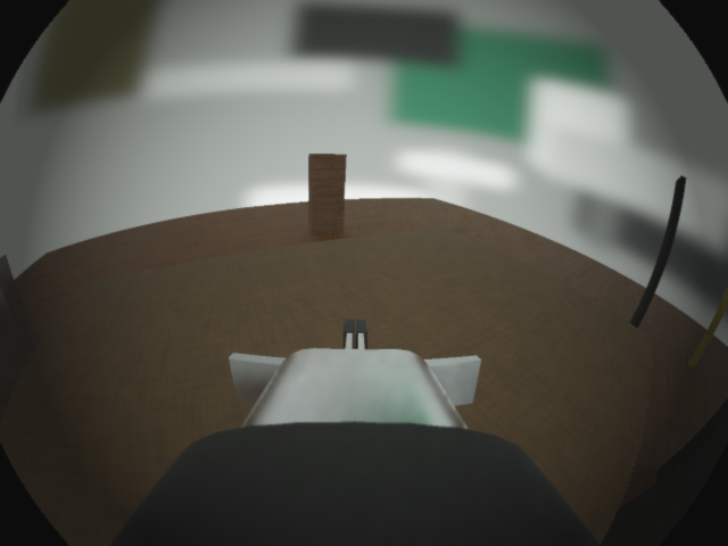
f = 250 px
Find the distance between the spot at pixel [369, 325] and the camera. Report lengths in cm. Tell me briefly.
29.2 centimeters from the camera.
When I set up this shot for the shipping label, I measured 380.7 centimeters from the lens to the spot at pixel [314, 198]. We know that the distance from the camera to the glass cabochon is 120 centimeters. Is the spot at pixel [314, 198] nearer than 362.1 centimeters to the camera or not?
no
